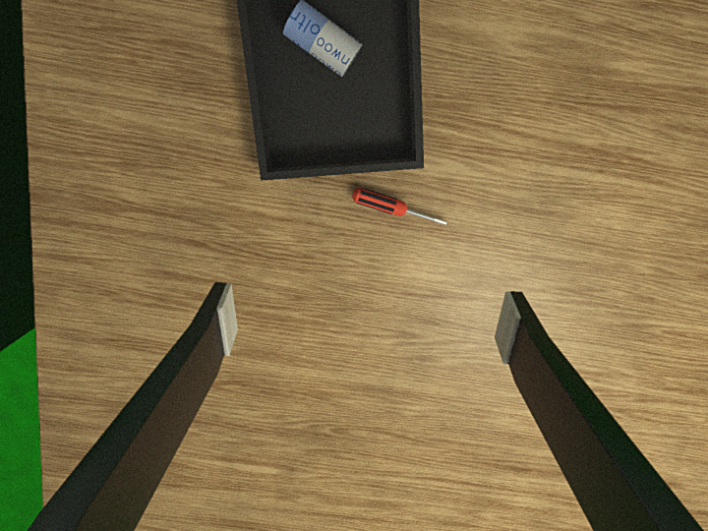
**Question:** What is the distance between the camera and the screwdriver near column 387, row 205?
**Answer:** 380 millimetres

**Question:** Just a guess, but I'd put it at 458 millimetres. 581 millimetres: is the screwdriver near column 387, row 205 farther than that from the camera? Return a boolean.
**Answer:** False

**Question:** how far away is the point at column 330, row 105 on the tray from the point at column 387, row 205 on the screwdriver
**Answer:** 87 millimetres

